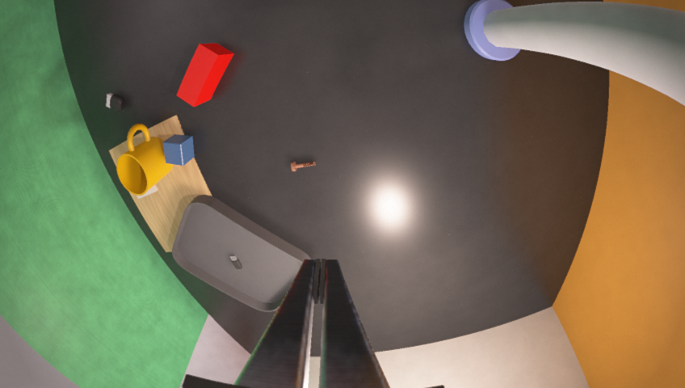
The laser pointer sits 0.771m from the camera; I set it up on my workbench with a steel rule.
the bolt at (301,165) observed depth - 0.389m
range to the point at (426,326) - 0.626m
